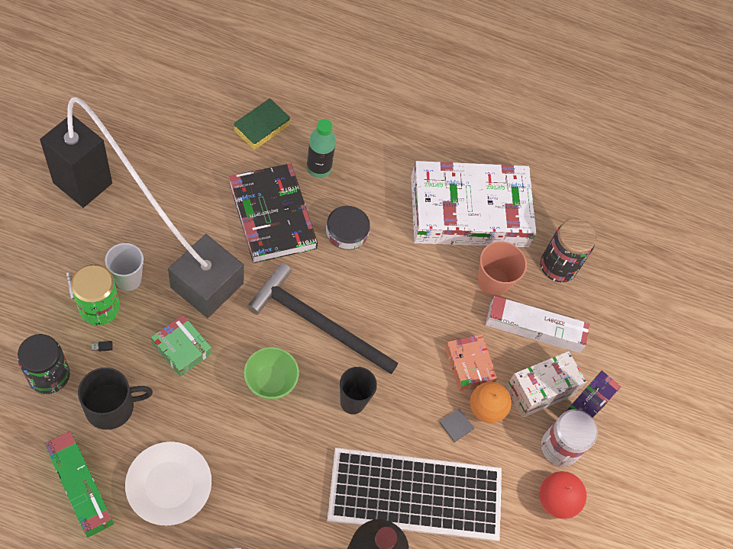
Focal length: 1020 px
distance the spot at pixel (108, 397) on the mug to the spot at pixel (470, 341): 67 centimetres
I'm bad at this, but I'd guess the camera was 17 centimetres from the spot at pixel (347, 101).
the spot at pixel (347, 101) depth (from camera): 216 centimetres
